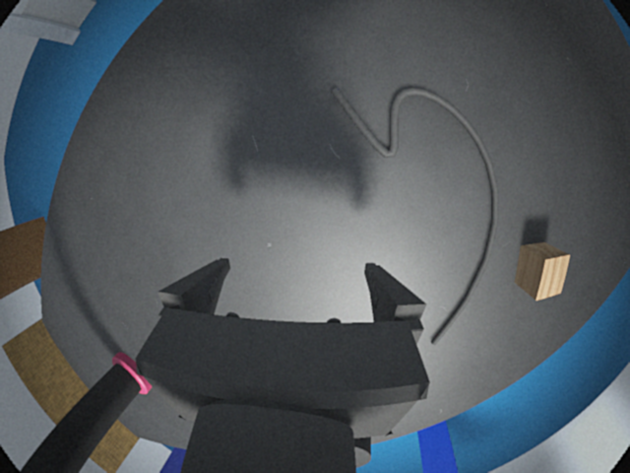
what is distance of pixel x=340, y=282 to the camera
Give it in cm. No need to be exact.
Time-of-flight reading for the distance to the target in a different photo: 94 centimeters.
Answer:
The range from the camera to pixel x=340, y=282 is 18 centimeters.
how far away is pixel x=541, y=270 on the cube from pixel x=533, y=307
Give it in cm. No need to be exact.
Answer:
The straight-line distance between pixel x=541, y=270 on the cube and pixel x=533, y=307 is 8 centimeters.
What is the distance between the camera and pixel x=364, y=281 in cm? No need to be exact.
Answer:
Relative to the camera, pixel x=364, y=281 sits at a depth of 18 centimeters.
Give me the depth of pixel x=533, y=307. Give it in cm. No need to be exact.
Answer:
Pixel x=533, y=307 is at a depth of 16 centimeters.
